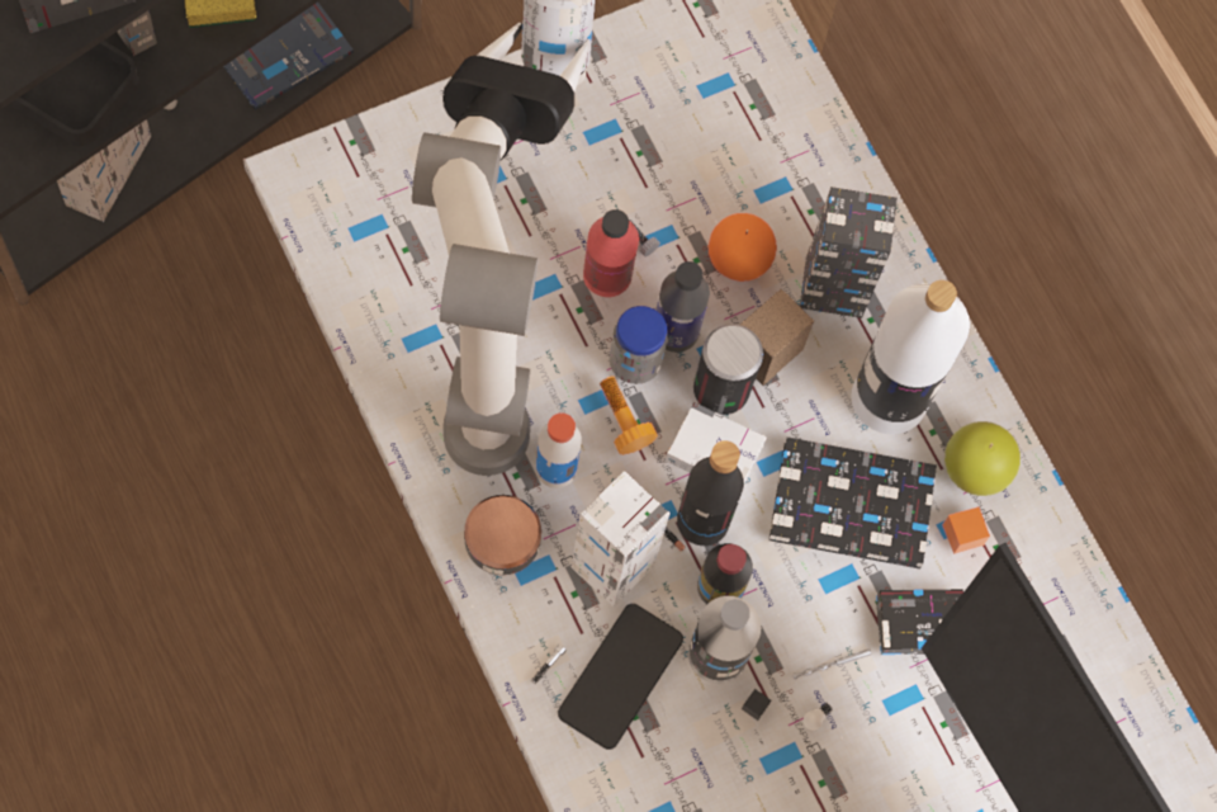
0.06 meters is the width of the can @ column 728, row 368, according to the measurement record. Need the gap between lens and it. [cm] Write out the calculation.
Real size ≈ 6.0 cm (as stated)
Edge pixels: (700, 360), (754, 378)
Size in the image = √((754 - 700)² + (378 - 360)²) = 57 px
Focal length ≈ 2340 px
Distance from the camera = focal length · real size / size in the image = 2340 · 6.0 / 57 = 246.3 cm
